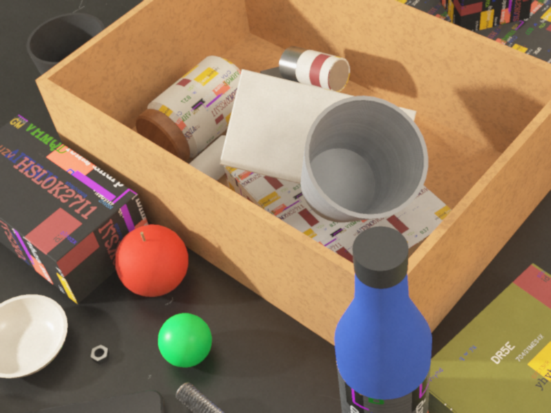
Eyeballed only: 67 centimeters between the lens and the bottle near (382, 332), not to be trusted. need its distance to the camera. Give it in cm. 49.8
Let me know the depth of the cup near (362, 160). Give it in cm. 68.3
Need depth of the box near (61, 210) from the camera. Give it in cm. 73.6
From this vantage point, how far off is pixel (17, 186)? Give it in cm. 75.9
